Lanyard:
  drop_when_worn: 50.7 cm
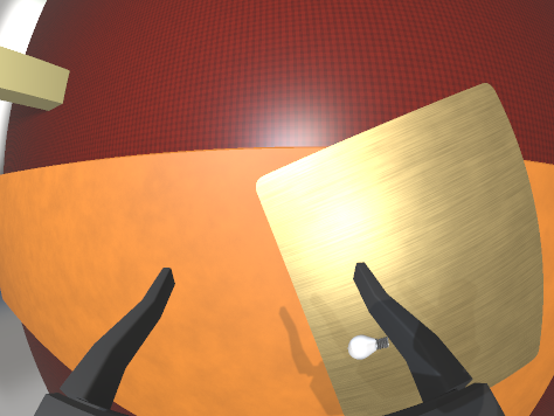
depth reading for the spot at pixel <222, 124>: 120.1 cm
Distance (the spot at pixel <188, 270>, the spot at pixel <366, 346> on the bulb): 23.1 cm
